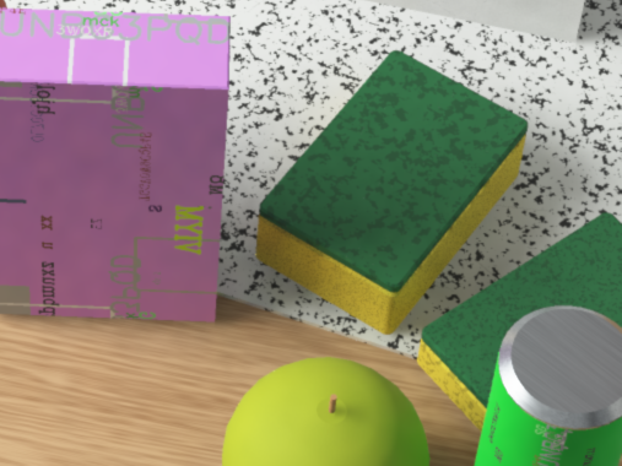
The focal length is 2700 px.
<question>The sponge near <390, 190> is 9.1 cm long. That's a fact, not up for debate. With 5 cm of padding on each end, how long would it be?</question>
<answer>19.1 cm</answer>
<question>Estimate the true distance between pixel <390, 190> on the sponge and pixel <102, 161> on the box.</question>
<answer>11.8 cm</answer>
